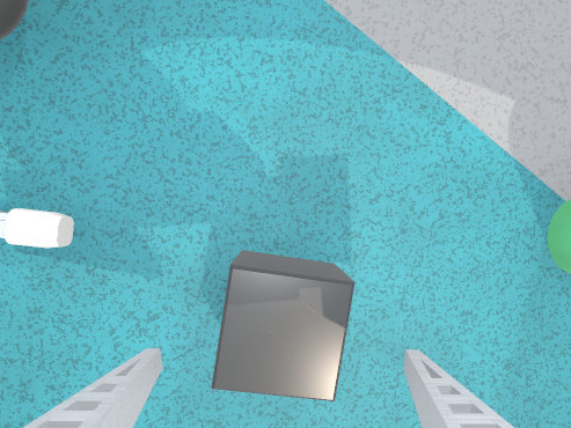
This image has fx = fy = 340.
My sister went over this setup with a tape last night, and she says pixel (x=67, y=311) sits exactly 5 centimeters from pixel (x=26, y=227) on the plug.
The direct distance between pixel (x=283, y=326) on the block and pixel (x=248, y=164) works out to 9 centimeters.
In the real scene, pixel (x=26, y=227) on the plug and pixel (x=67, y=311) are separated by 5 centimeters, point to point.
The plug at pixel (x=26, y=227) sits 17 centimeters from the camera.
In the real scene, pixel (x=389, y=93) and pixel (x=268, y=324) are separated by 14 centimeters, point to point.
